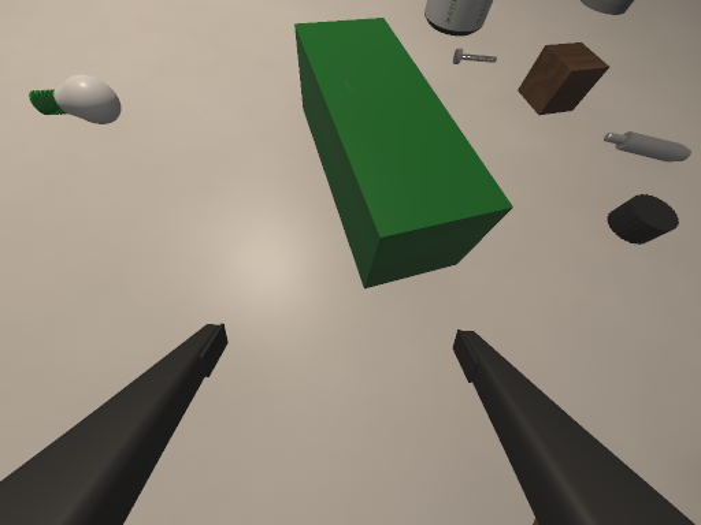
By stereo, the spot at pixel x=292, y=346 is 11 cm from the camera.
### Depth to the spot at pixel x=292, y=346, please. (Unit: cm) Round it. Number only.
11

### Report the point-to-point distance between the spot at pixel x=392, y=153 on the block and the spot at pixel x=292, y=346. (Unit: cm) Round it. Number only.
9

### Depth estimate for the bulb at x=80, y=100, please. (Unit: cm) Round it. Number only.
14

